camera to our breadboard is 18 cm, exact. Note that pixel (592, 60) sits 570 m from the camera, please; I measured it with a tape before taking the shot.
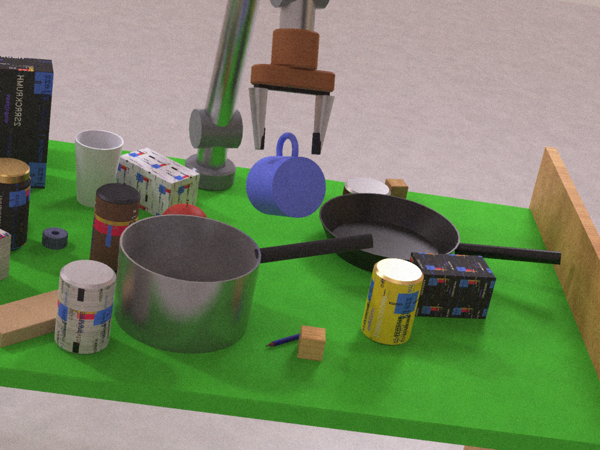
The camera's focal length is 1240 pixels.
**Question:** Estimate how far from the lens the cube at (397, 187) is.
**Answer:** roughly 226 cm

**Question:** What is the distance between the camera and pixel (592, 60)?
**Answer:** That 570 m doesn't fit this picture. I'd estimate 569 cm.

